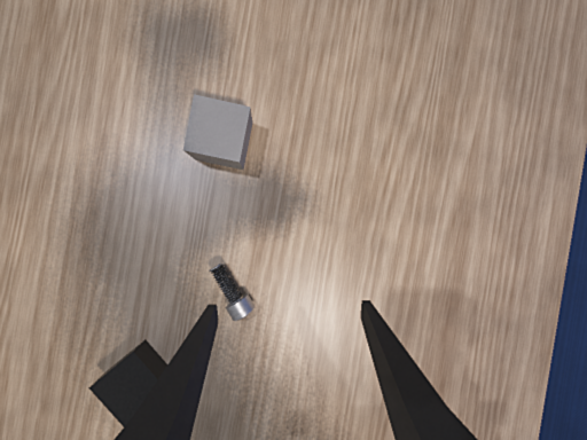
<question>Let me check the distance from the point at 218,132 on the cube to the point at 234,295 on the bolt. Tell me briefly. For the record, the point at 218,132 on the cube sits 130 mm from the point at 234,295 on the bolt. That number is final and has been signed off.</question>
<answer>130 mm</answer>
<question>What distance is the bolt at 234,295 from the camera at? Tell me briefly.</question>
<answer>269 mm from the camera.</answer>
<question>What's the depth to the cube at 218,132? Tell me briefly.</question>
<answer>240 mm from the camera.</answer>
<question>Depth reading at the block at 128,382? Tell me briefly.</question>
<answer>253 mm from the camera.</answer>
